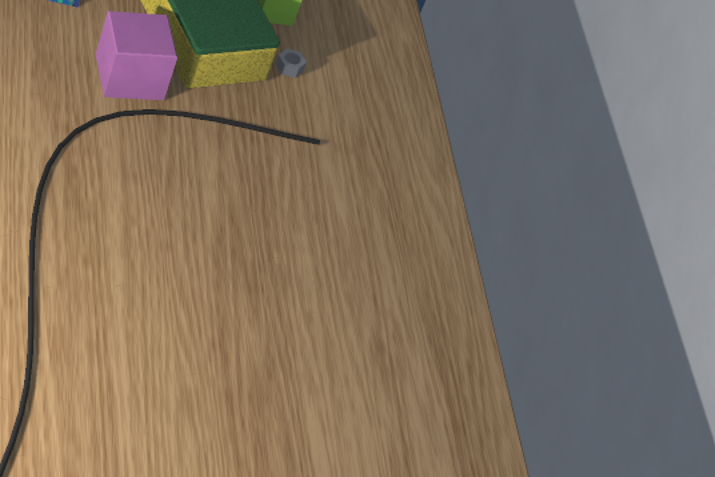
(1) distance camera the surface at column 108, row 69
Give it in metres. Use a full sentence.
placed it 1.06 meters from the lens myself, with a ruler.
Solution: The z-distance from the camera to the surface at column 108, row 69 is 1.06 meters.
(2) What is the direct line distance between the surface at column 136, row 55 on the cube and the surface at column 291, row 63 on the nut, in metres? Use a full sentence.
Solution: The 3D distance between the surface at column 136, row 55 on the cube and the surface at column 291, row 63 on the nut comes to 0.11 meters.
